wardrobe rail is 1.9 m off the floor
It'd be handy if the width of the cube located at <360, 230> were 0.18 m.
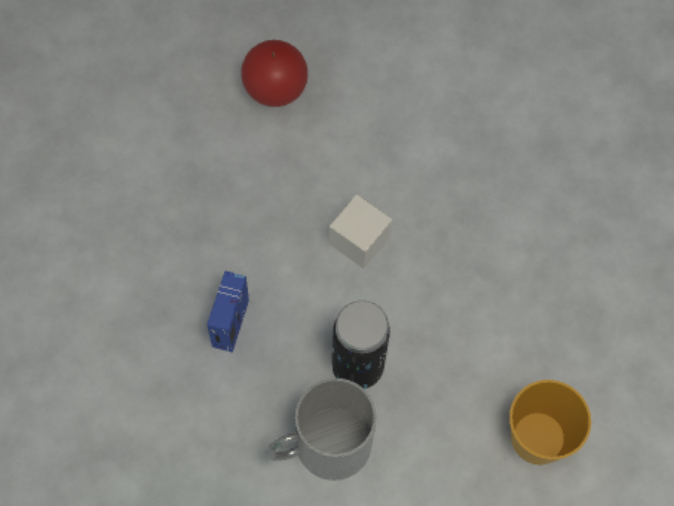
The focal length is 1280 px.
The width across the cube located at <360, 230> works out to 0.06 m.
